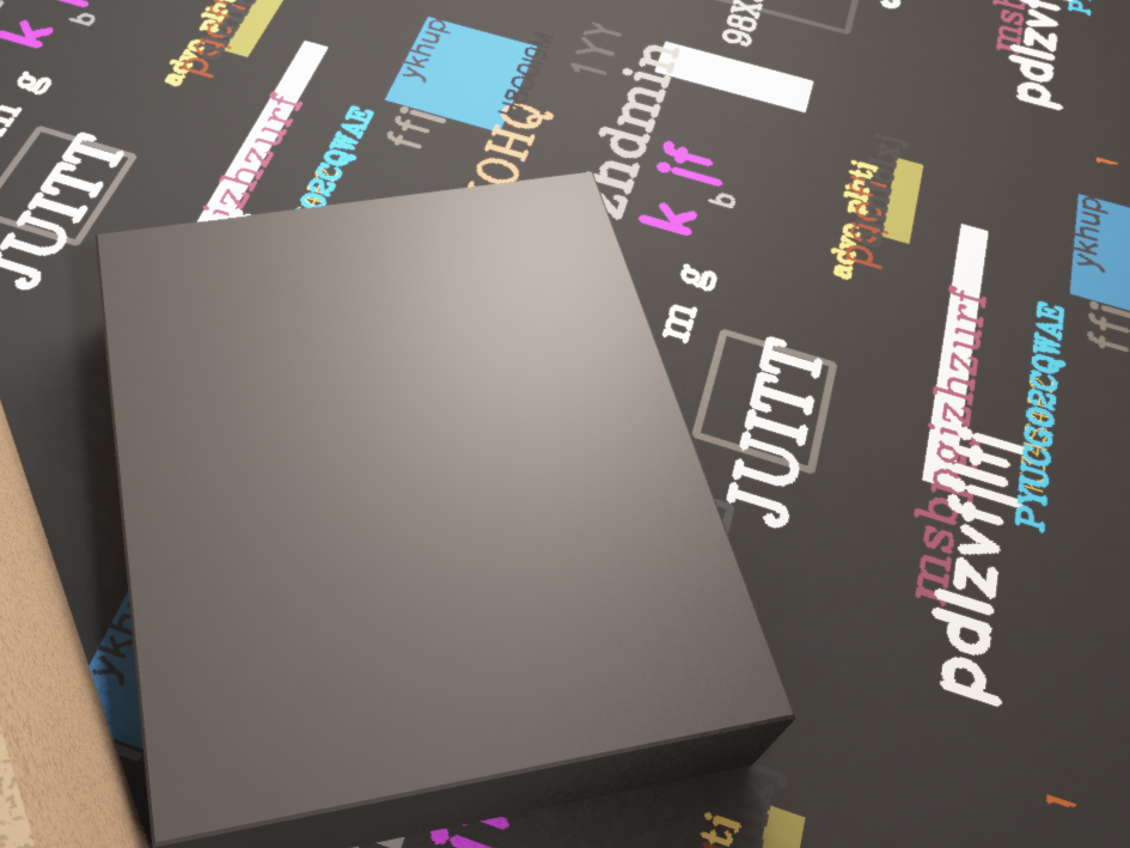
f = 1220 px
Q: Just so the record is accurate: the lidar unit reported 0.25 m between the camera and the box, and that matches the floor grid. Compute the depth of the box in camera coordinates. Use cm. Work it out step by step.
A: Distance from the camera = 25.0 cm (your figure)
No estimate is needed, so the answer is 25.0 cm.
